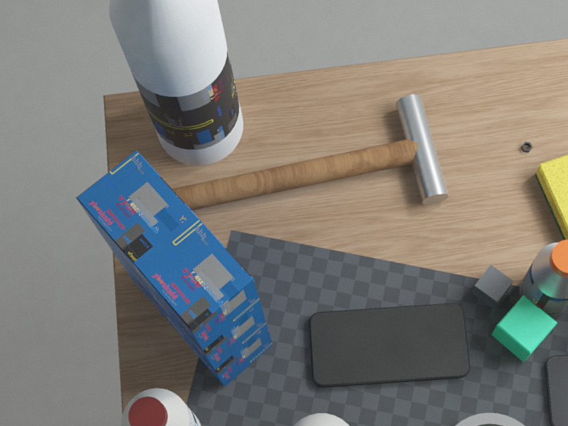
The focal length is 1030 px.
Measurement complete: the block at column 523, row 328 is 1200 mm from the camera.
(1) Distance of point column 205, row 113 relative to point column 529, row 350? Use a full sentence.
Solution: As the crow flies, point column 529, row 350 to point column 205, row 113 is 471 mm.
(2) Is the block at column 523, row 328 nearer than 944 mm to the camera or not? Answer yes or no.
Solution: No.
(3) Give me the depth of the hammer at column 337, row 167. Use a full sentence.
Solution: Seen from the camera, the hammer at column 337, row 167 lies at a depth of 1305 mm.
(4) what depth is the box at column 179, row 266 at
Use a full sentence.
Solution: The camera sees the box at column 179, row 266 at a depth of 1000 mm.
